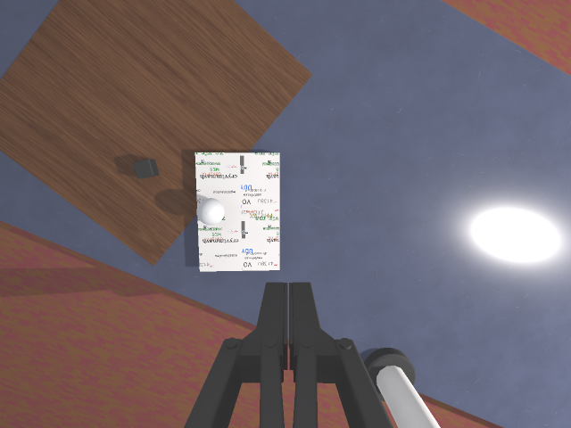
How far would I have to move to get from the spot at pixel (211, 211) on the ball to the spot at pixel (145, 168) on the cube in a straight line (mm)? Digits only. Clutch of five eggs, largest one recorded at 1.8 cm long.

120

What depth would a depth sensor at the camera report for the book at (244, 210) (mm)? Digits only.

448

